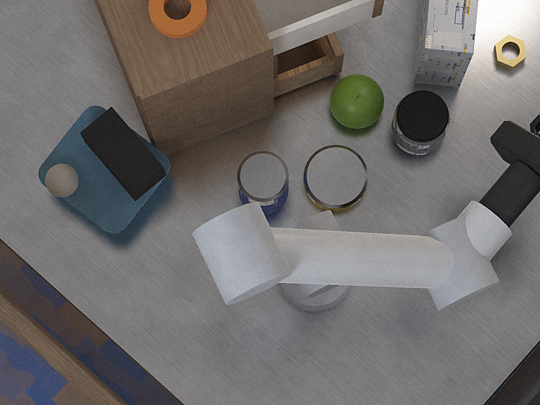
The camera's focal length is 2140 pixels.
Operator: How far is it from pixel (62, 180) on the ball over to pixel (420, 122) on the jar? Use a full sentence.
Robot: The distance from pixel (62, 180) on the ball to pixel (420, 122) on the jar is 0.47 m.
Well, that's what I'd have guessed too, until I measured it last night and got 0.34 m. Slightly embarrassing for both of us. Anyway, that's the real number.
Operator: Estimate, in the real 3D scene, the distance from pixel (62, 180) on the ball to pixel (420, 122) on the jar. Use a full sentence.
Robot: A string stretched from pixel (62, 180) on the ball to pixel (420, 122) on the jar would measure 0.34 m.
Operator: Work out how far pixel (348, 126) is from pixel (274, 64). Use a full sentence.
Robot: The Euclidean distance from pixel (348, 126) to pixel (274, 64) measures 0.16 m.
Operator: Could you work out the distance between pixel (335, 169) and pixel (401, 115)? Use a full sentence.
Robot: The distance from pixel (335, 169) to pixel (401, 115) is 0.09 m.
